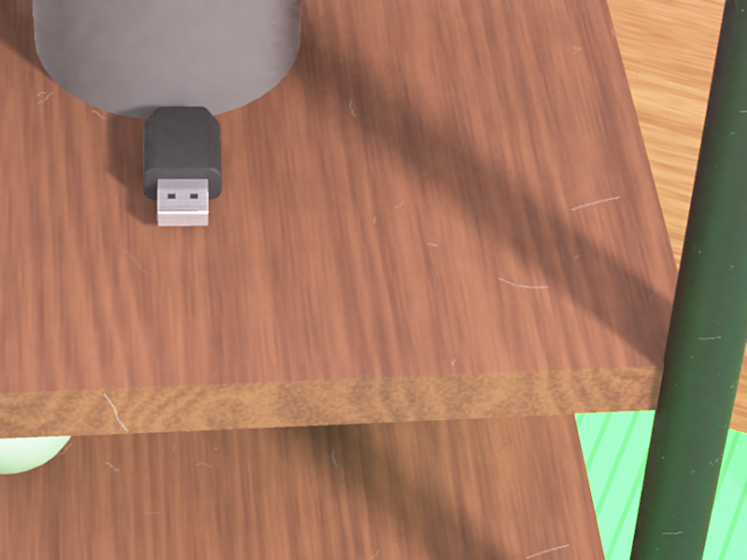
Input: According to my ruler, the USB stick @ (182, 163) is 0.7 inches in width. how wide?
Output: 0.7 inches
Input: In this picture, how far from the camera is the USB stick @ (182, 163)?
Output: 23.7 inches
